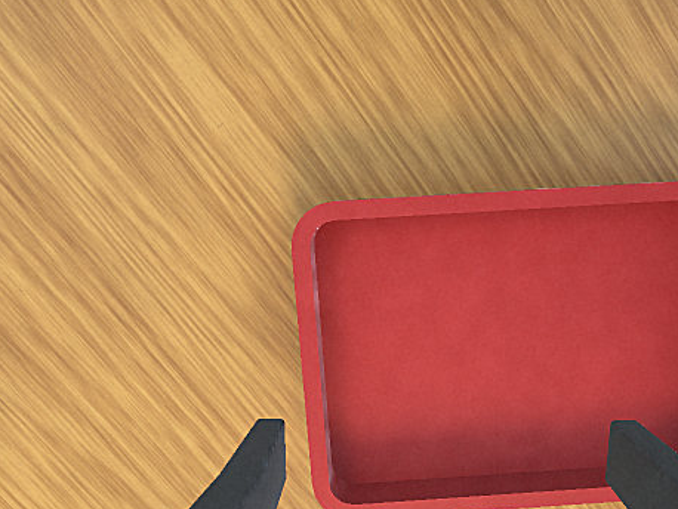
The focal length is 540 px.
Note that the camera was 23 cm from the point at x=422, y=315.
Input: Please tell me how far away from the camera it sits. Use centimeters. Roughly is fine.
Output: 23
